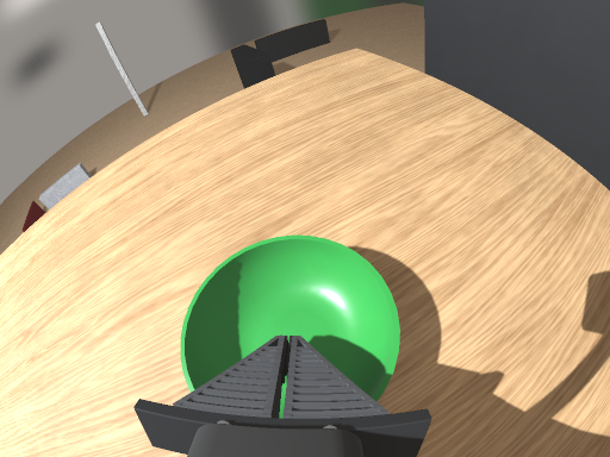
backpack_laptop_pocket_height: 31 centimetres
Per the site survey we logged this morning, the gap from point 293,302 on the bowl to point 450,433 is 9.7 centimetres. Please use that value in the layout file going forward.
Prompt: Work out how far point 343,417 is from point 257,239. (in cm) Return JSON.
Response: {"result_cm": 12.3}

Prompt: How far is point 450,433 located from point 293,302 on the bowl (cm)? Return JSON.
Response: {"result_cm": 9.7}

